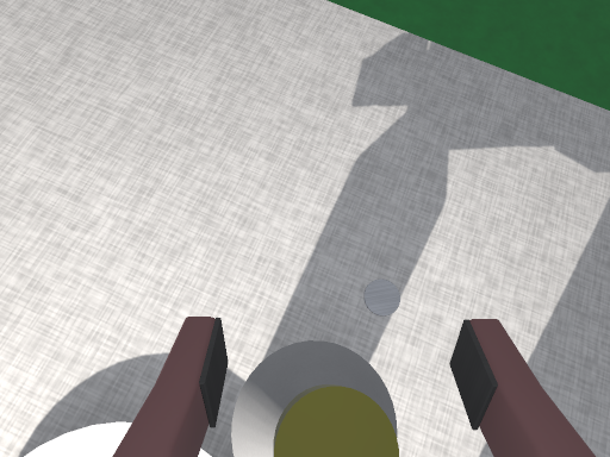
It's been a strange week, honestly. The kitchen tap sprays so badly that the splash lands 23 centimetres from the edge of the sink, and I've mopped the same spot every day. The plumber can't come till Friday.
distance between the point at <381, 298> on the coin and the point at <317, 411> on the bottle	17 centimetres
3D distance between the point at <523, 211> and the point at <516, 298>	7 centimetres
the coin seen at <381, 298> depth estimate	26 centimetres
